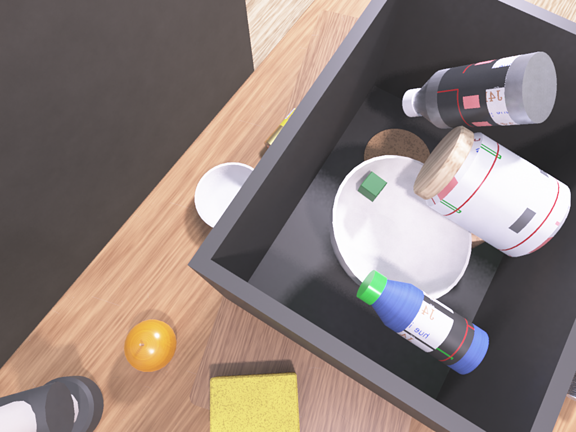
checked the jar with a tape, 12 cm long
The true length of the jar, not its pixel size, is 12 cm.
